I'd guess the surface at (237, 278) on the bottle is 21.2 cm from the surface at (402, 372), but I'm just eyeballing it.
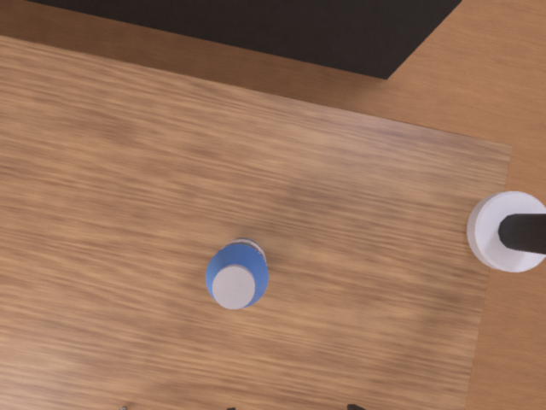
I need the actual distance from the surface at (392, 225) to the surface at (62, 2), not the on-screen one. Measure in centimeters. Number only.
109.4

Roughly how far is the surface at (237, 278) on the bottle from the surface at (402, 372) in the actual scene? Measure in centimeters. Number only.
27.8

